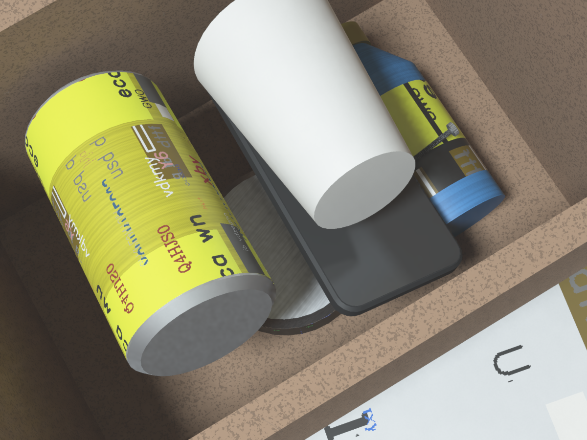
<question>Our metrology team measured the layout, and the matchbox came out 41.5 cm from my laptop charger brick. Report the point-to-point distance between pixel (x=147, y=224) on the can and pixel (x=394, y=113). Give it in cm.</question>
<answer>15.7 cm</answer>
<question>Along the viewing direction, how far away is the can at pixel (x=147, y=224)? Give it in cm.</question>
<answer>37.6 cm</answer>
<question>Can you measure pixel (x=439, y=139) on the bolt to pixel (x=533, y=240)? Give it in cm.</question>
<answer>13.4 cm</answer>
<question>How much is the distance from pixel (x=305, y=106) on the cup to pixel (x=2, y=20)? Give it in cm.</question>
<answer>12.3 cm</answer>
